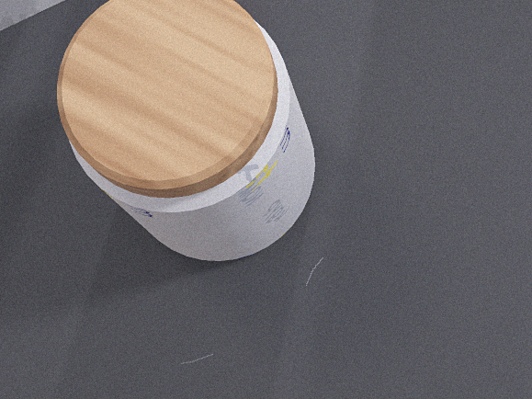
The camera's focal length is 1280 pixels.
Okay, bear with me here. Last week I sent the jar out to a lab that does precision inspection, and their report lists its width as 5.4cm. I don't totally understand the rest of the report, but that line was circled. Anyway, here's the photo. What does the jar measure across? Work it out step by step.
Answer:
Actual size = 5.4 cm (from the question)
So the width is 5.4 cm.
